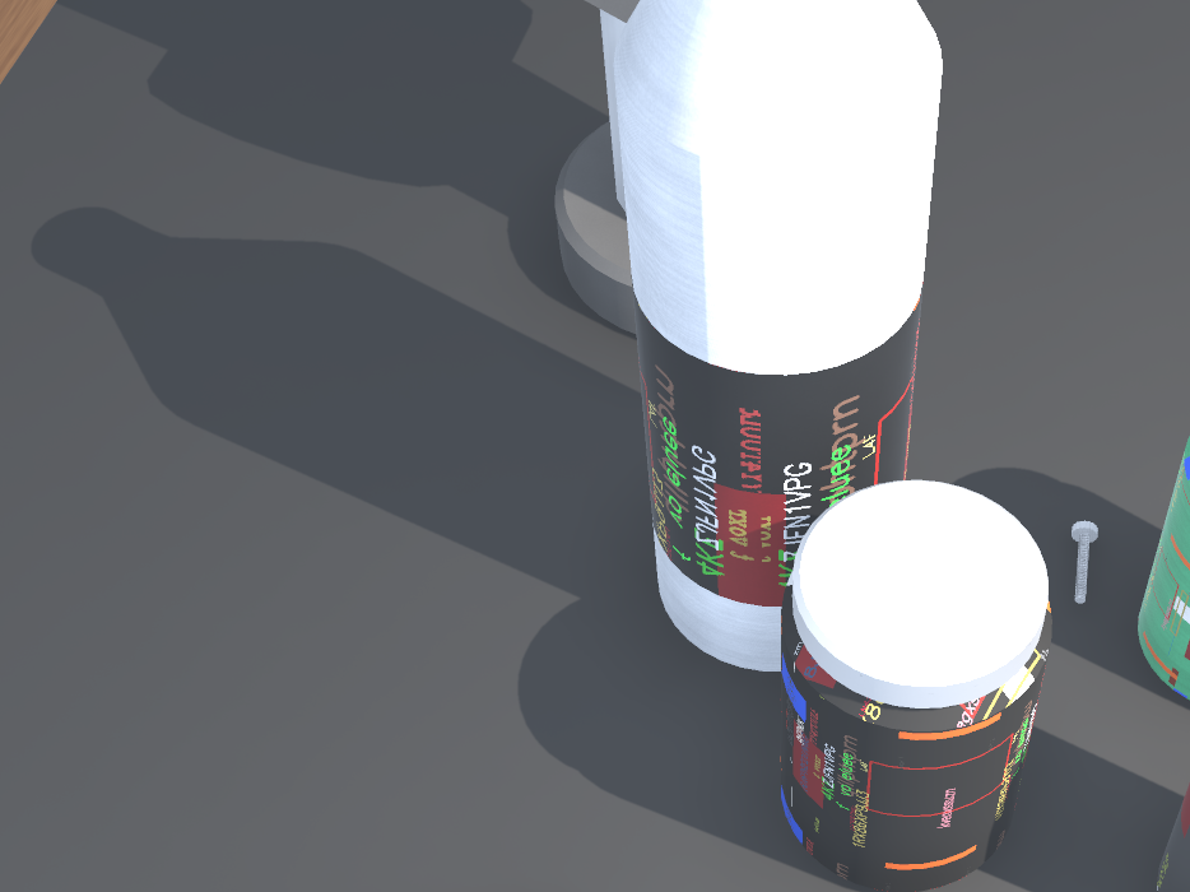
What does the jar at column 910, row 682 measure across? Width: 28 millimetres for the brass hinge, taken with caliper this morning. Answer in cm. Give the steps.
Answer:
Distance ≈ 51.9 cm
Endpoints: (782, 685), (1040, 687)
Size in the image = √((1040 - 782)² + (687 - 685)²) = 258 px
Focal length ≈ 1800 px
Real size = distance × size in the image / focal length = 51.9 × 258 / 1800 = 7.4 cm
